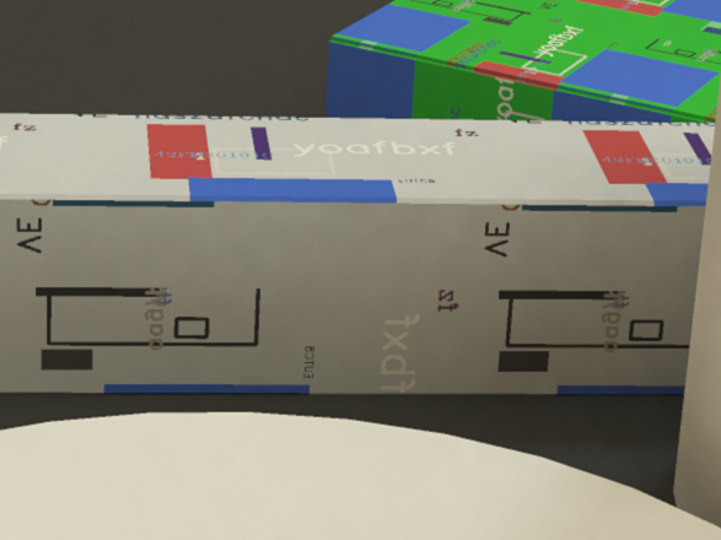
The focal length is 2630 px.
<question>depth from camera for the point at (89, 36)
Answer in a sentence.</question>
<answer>Along the camera's viewing axis, the point at (89, 36) is 70.5 centimetres out.</answer>
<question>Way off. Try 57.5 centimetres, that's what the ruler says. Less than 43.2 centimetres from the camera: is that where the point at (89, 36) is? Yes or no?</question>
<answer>No</answer>
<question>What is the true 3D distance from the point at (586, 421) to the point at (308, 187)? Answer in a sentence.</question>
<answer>The vector from the point at (586, 421) to the point at (308, 187) has a length of 5.8 centimetres.</answer>
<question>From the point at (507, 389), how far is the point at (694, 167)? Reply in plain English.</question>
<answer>Straight-line distance, the point at (507, 389) to the point at (694, 167): 4.7 centimetres.</answer>
